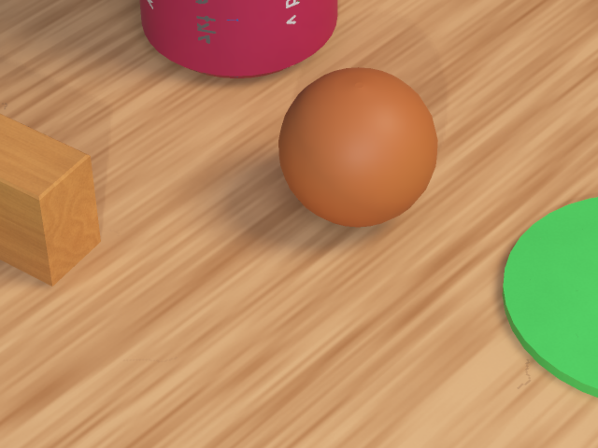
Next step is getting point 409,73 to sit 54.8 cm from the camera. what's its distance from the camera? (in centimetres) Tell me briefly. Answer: The depth of point 409,73 is 66.4 cm.
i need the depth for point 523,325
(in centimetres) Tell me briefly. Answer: The camera is separated from point 523,325 by 56.2 cm.
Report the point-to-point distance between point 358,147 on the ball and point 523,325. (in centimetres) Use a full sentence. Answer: The distance from point 358,147 on the ball to point 523,325 is 7.9 cm.
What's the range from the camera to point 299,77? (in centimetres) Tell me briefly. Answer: The distance between the lens and point 299,77 is 66.2 cm.
